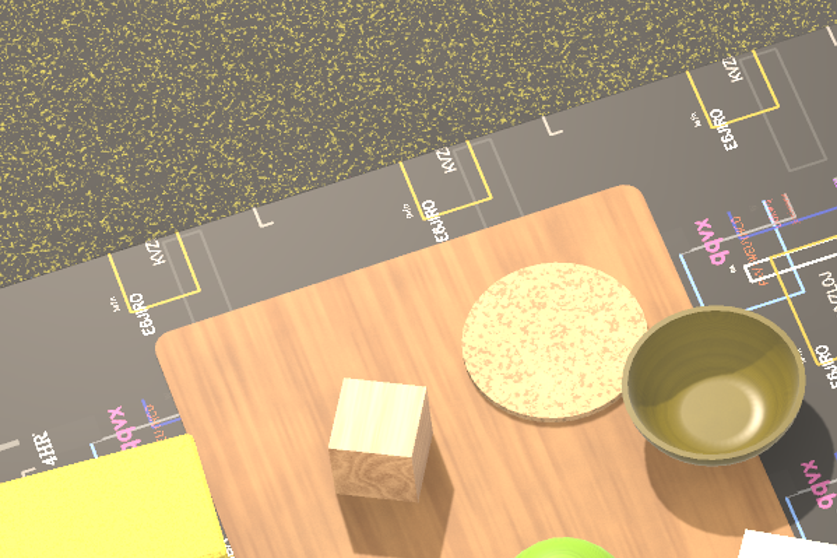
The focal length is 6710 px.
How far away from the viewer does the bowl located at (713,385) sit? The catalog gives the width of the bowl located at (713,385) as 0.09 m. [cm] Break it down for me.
True size: about 9.0 cm (as stated)
Opposite edges: (652, 445), (774, 323)
Size in the image = sqrt((774 - 652)^2 + (445 - 323)^2) = 173 px
Depth = focal length * true size / size in the image = 6710 * 9.0 / 173 = 349.1 cm
